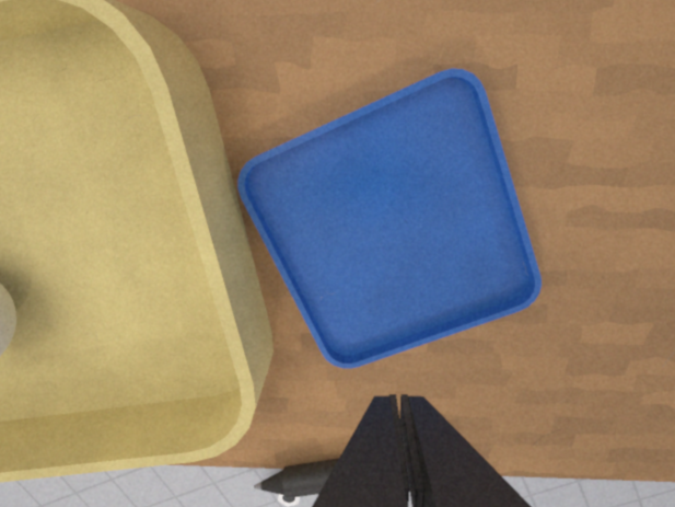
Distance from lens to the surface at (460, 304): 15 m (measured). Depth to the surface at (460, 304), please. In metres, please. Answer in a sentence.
15 m can't be right. It looks like about 0.208 m.
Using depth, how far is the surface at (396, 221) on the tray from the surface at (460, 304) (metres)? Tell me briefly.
0.055 m
